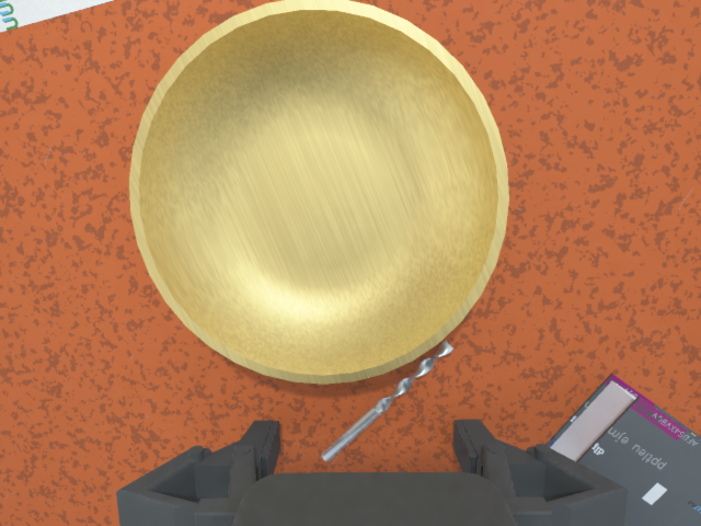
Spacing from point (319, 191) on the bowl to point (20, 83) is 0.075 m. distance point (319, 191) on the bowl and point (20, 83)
As the crow flies, point (319, 191) on the bowl to point (20, 83) is 0.075 m.
